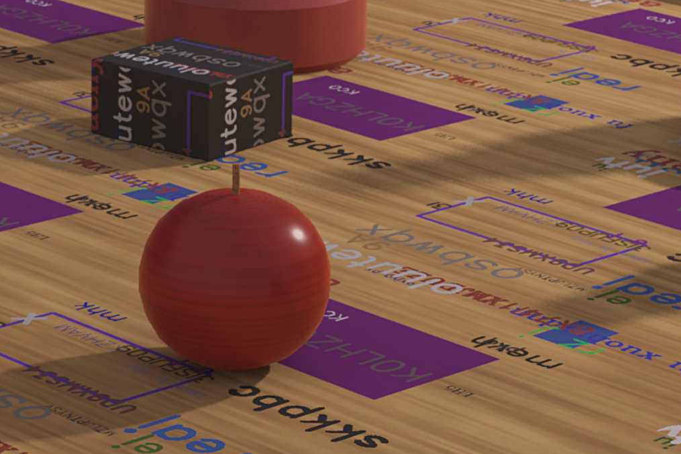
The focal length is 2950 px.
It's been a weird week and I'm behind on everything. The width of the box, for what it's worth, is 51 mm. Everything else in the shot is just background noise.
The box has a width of 51 mm.
